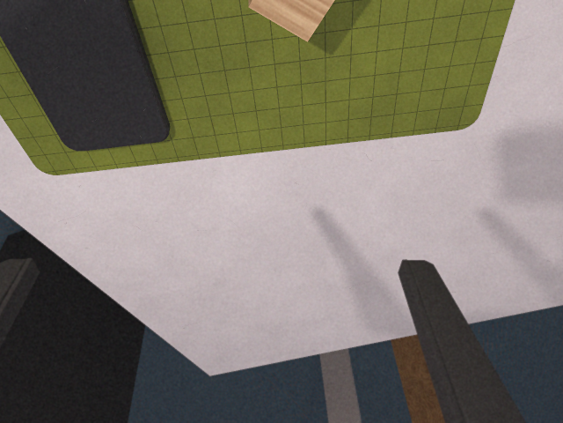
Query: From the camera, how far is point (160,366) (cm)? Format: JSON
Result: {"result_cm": 208.2}
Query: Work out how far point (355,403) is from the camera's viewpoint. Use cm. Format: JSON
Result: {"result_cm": 174.6}
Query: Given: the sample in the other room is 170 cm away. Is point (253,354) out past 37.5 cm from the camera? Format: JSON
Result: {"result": true}
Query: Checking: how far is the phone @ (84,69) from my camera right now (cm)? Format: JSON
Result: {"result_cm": 23.3}
